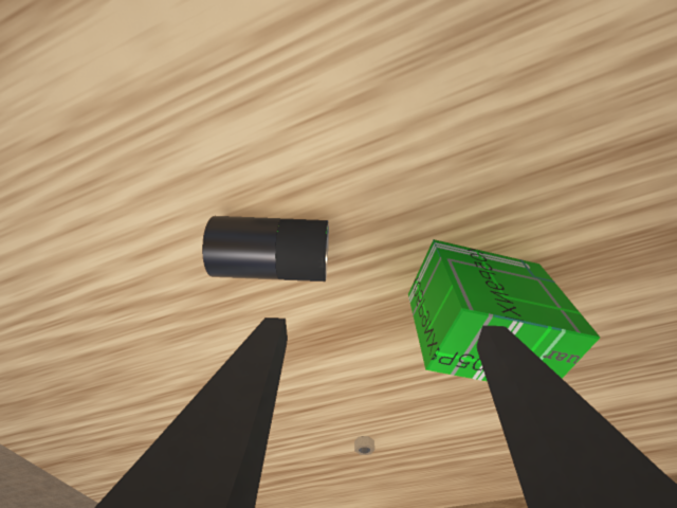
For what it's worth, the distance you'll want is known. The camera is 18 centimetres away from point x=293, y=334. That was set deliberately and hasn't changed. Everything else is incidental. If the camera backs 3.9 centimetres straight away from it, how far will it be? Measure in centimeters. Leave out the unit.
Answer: 21.9
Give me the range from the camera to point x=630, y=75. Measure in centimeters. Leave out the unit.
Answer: 11.2
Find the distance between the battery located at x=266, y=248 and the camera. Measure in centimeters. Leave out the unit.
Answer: 12.5
